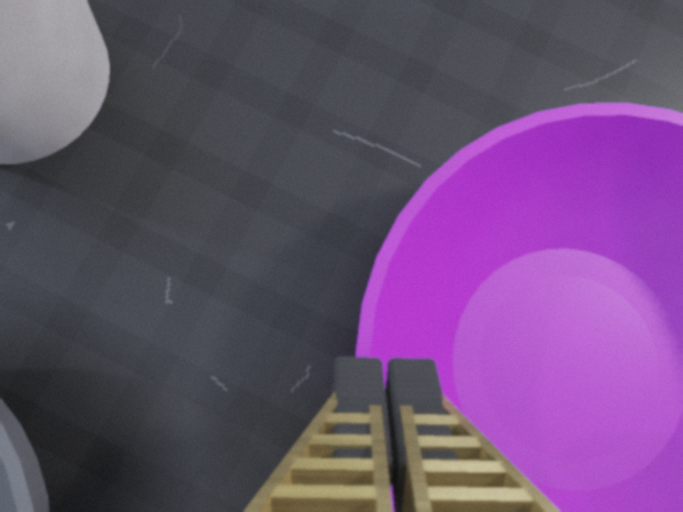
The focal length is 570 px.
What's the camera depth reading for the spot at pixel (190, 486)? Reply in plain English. That's 15.5 centimetres.
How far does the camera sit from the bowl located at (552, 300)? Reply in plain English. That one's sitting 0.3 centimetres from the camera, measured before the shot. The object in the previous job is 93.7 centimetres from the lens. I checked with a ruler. 0.3 centimetres can't be right. It looks like about 16.4 centimetres.
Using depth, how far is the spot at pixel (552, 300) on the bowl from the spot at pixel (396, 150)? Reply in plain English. 6.3 centimetres or so.
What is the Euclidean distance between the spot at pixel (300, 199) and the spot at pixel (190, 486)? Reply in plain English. Around 8.5 centimetres, point to point.
